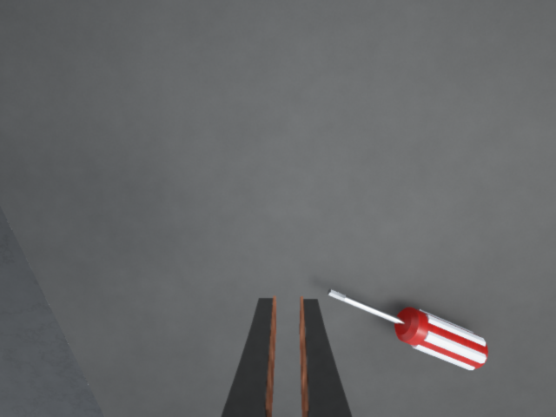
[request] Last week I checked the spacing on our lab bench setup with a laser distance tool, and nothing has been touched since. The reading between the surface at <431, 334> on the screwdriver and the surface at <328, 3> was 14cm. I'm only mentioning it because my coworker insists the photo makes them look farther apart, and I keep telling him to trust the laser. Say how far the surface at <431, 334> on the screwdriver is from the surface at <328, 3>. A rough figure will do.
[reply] 14cm.
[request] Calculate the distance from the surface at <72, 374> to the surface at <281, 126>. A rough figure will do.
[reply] About 111cm.
